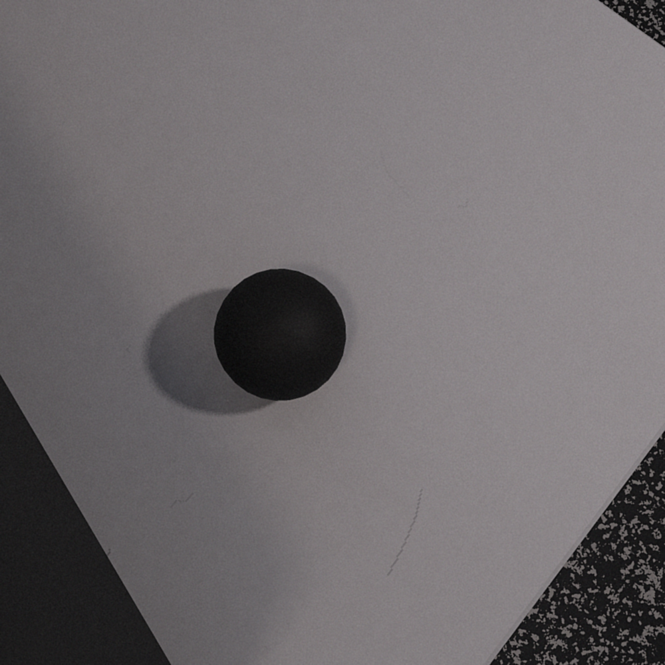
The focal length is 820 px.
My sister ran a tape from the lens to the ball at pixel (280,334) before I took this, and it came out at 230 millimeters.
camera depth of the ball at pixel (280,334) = 230 millimeters
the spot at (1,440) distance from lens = 230 millimeters
